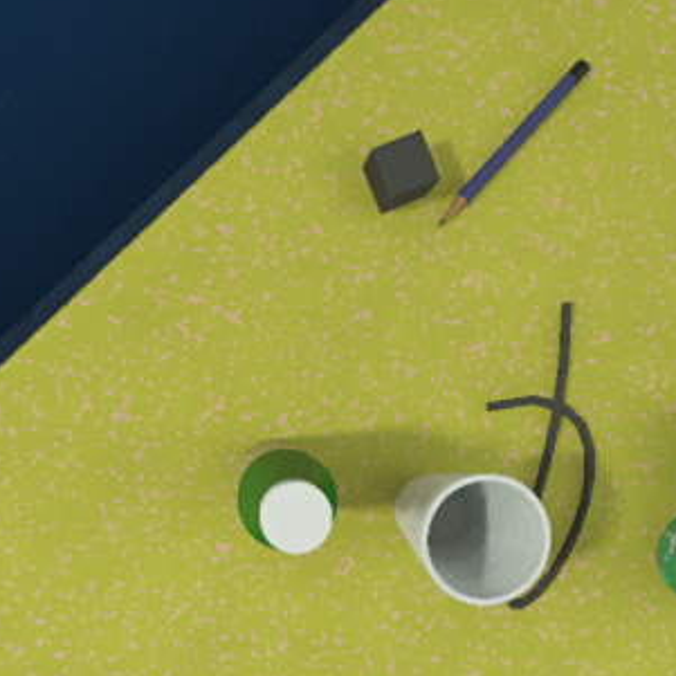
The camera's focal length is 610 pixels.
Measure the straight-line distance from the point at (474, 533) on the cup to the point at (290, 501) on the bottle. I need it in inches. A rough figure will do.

Roughly 7 inches.

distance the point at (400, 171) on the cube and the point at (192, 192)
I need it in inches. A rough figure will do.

Roughly 5 inches.

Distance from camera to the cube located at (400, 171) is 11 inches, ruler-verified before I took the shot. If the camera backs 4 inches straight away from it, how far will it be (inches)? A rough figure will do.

15 inches.

